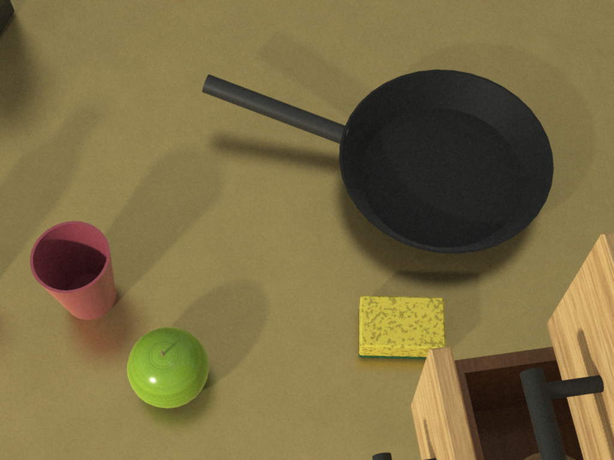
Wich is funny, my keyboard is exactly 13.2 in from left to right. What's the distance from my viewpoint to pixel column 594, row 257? Somewhere near 17 in.
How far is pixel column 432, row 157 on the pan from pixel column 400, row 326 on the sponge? About 9.1 in, straight-line.
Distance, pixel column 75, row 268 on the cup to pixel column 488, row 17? approx 23.6 in
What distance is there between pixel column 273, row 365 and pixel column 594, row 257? I'd say 24.9 in.
